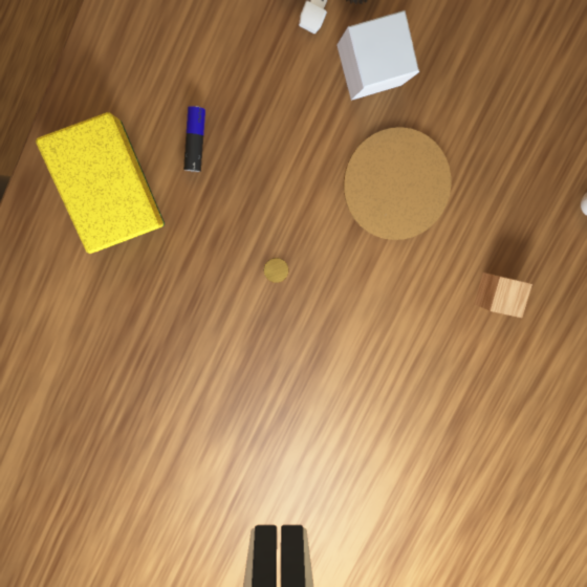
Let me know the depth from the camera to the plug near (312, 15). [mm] 400 mm
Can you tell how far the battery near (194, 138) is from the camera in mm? 401 mm
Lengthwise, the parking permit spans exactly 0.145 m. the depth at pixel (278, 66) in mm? 411 mm
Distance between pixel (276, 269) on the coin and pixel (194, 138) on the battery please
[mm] 128 mm
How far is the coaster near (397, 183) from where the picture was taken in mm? 435 mm
